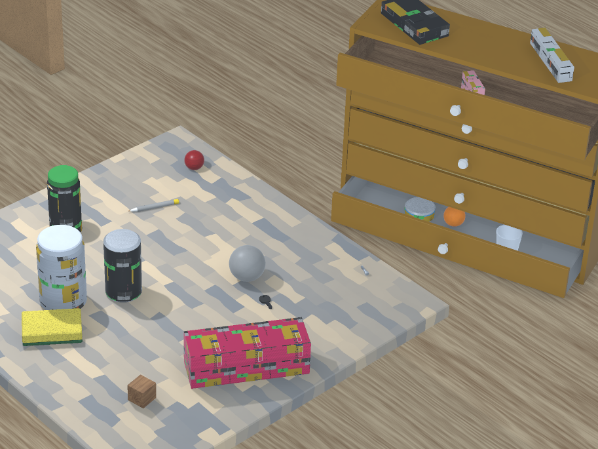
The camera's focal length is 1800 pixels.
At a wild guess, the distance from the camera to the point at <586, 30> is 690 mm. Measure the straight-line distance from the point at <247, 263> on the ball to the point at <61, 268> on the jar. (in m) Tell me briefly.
Somewhere around 0.34 meters.
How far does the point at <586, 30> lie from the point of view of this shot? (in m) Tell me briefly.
Looks like 5.86 meters.
